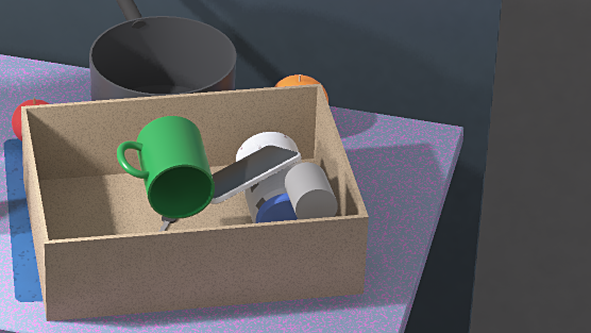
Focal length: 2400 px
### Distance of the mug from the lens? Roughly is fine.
3 metres

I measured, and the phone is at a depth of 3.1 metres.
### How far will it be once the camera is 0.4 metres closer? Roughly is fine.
2.7 metres

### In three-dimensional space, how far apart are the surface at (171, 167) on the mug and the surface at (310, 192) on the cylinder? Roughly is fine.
0.2 metres

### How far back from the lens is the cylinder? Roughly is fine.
3 metres

